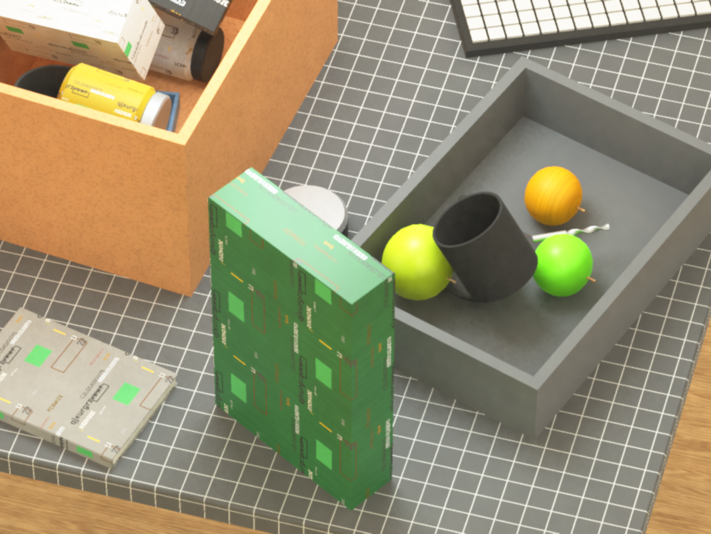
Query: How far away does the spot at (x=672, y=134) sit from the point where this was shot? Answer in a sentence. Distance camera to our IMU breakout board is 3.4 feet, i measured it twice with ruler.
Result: The distance between the lens and the spot at (x=672, y=134) is 13.1 feet.
